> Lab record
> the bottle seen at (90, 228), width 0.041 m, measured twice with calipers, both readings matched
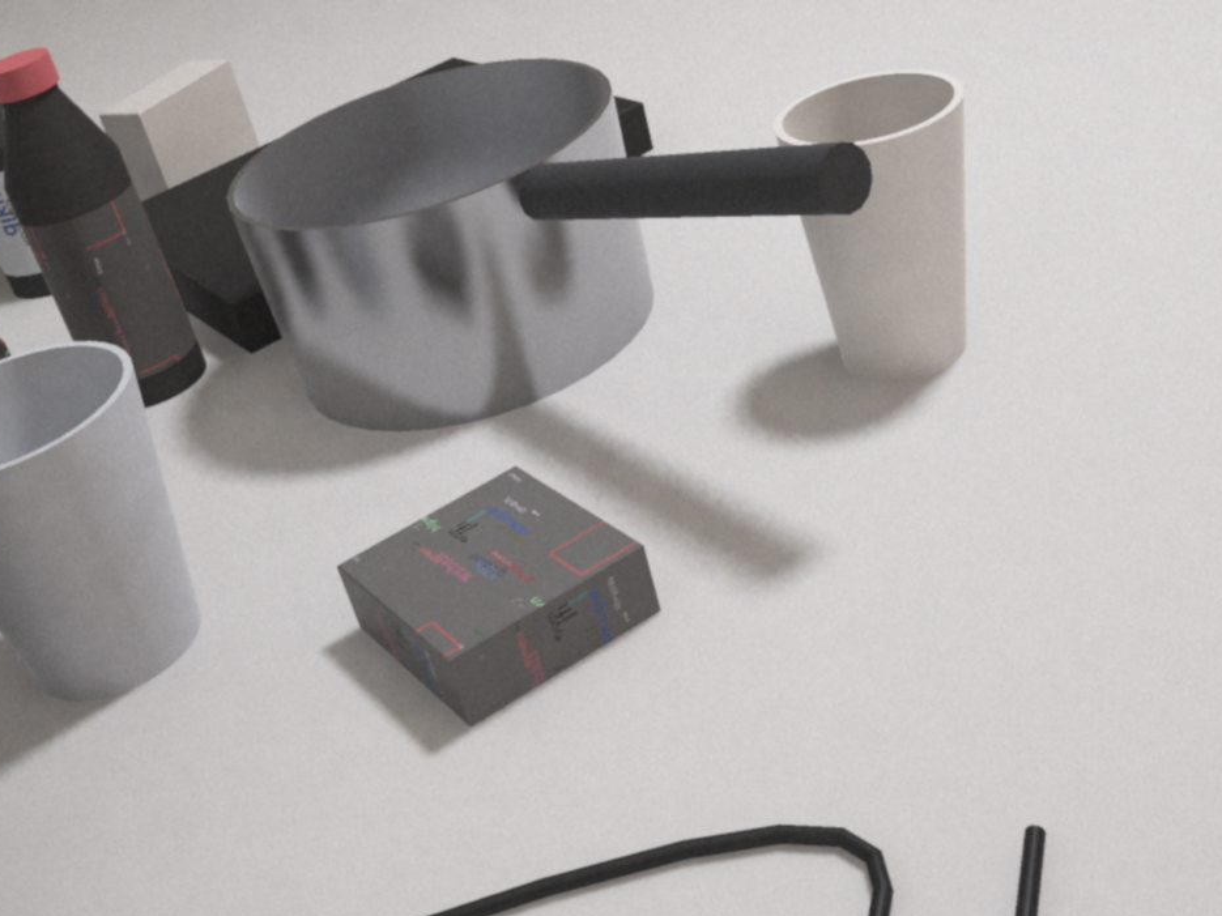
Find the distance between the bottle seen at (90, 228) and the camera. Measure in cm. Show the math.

Actual size ≈ 4.1 cm (given)
Edge pixels: (32, 252), (141, 204)
Size in pixels = √((141 − 32)² + (252 − 204)²) = 119 px
Focal length ≈ 1640 px
Distance from the camera = focal length × actual size ÷ size in pixels = 1640 × 4.1 ÷ 119 = 56.5 cm
